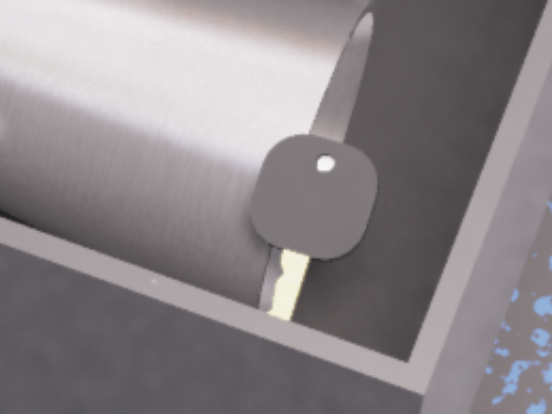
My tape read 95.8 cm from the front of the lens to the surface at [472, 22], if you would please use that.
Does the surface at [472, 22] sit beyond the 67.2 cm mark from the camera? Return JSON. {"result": true}
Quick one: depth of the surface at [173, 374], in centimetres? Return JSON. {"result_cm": 79.2}
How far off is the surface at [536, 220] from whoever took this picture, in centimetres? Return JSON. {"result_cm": 92.1}
